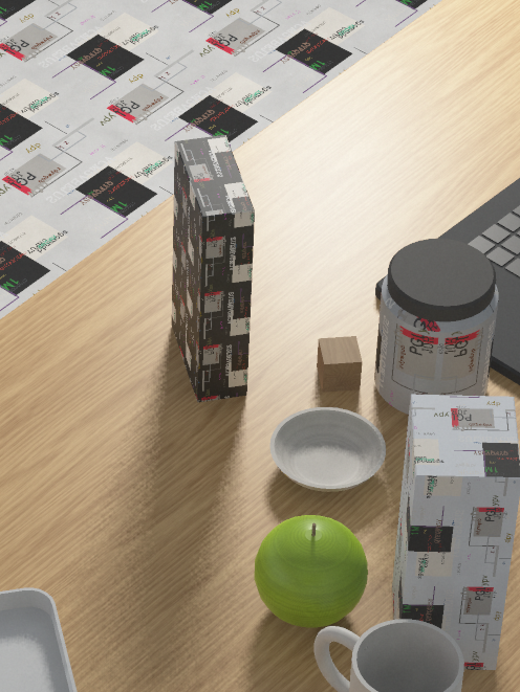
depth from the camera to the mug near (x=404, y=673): 6.1 feet
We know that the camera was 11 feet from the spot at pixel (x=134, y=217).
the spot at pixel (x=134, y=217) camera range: 11 feet
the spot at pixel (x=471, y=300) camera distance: 6.5 feet
